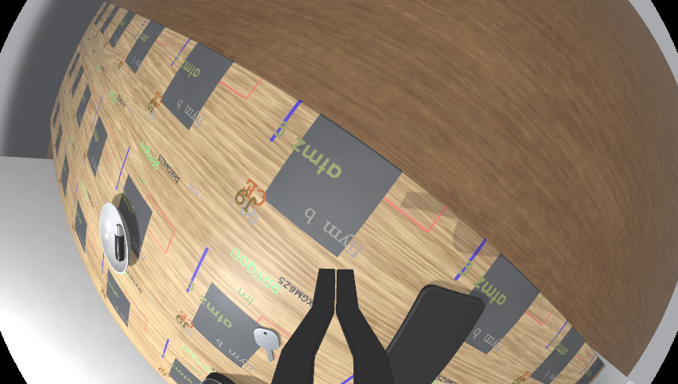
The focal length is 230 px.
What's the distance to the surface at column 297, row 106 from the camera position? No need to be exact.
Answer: 19cm.
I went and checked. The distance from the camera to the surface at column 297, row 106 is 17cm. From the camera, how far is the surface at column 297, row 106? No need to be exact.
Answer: 17cm.
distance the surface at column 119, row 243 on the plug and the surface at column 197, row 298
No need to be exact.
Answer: 14cm.
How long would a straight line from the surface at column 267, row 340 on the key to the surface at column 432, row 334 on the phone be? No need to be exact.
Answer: 15cm.
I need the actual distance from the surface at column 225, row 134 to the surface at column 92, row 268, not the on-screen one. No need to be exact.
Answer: 43cm.
